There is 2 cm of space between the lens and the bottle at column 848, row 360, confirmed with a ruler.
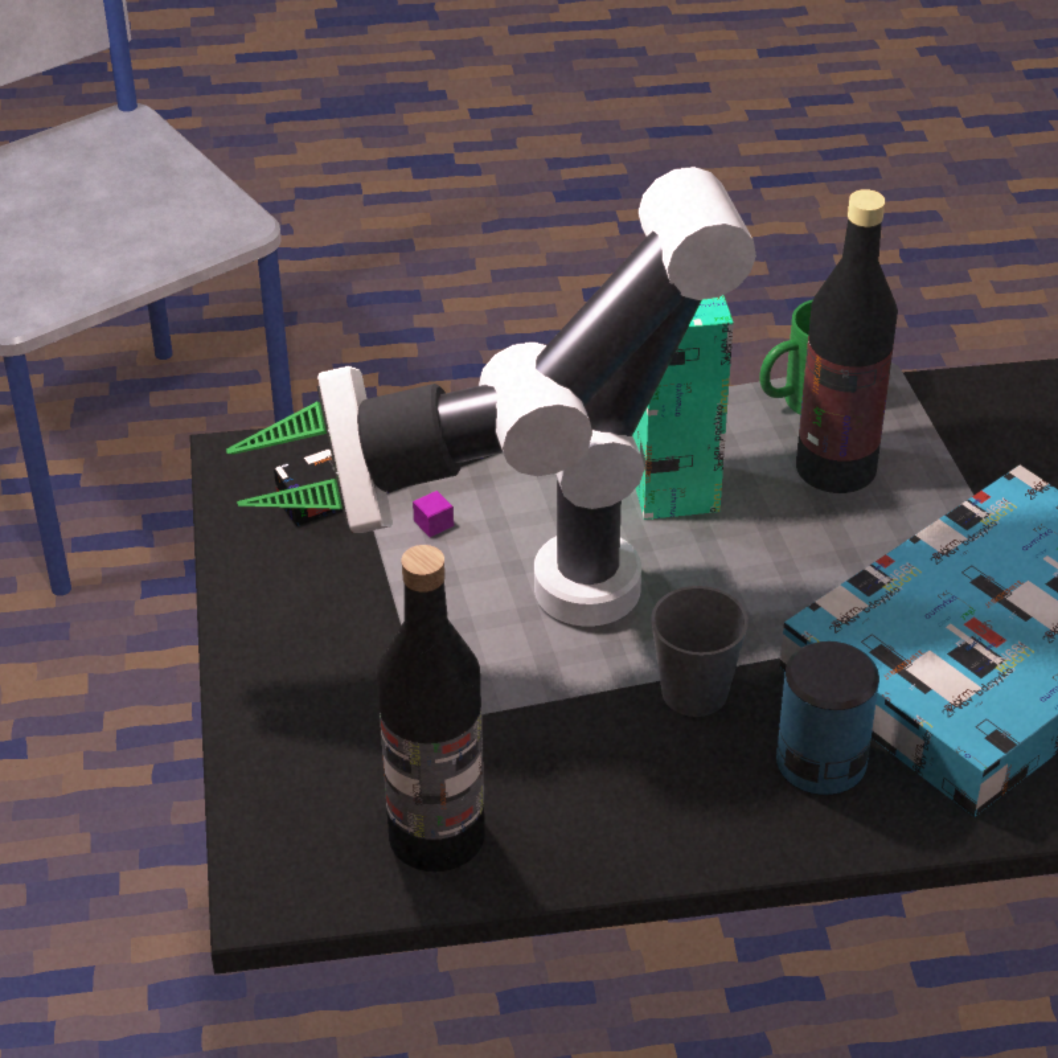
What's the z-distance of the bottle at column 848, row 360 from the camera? 2 cm can't be right. It looks like about 2 meters.
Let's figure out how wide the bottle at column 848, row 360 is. 0.07 meters
